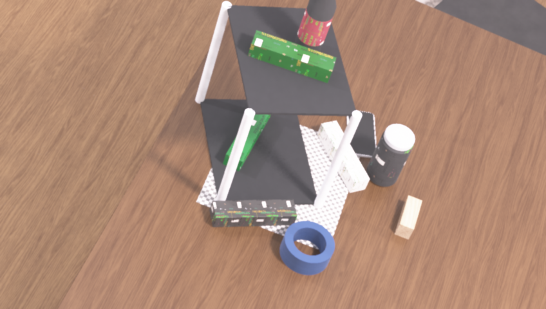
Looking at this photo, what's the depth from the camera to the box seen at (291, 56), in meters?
2.75 m
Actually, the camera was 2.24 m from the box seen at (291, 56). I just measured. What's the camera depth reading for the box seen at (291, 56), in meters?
2.24 m
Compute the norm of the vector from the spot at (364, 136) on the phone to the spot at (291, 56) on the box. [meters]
0.38 m
